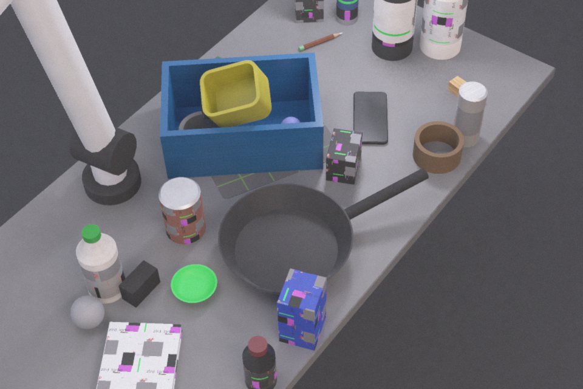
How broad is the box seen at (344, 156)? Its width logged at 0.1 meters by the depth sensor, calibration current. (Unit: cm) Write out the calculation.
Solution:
True size = 10.0 cm (given)
Answer: 10.0 cm
